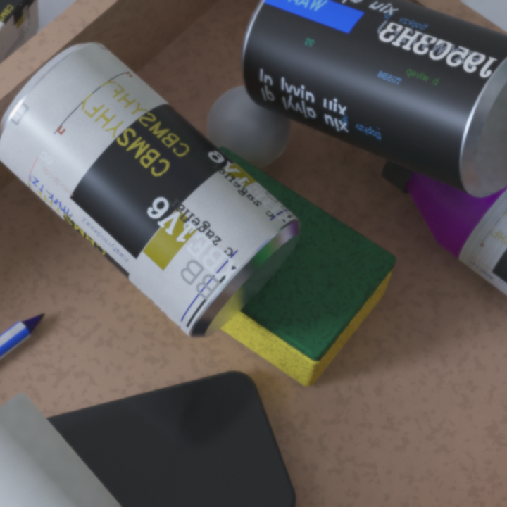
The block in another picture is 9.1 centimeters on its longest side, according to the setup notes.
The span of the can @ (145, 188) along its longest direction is 13 centimeters.
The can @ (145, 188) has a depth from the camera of 61 centimeters.
